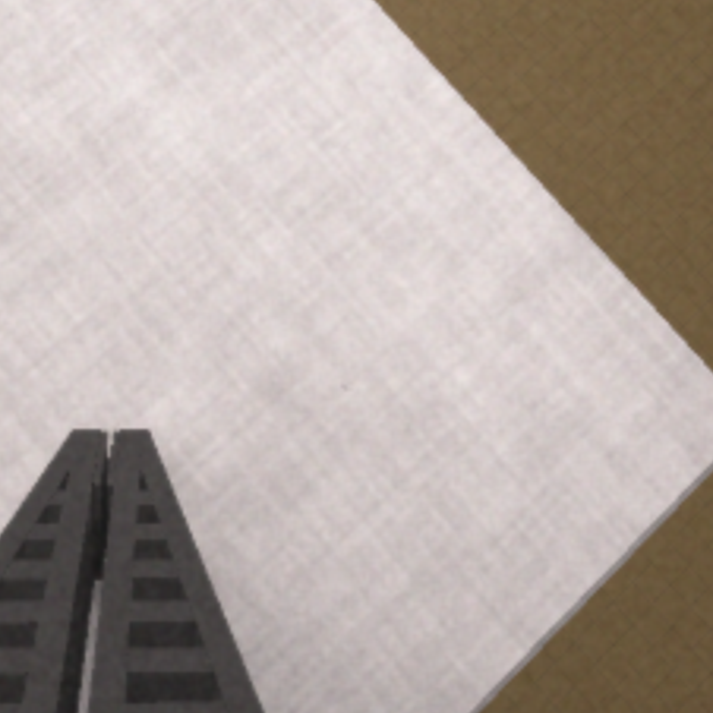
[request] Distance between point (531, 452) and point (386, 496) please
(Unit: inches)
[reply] 1in
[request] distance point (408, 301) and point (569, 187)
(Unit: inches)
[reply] 36.4in
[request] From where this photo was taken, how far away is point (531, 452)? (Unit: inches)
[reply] 7.1in
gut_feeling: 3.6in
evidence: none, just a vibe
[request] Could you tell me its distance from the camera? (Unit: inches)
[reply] 7.1in
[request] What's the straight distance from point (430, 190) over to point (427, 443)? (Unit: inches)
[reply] 1.7in
